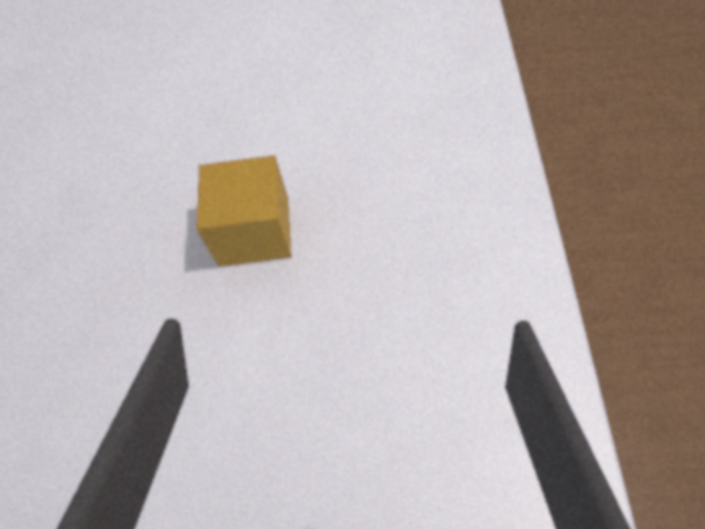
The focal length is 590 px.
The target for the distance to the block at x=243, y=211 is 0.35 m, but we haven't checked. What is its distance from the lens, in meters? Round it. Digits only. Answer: 0.31
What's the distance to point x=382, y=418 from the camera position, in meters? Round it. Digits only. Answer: 0.29
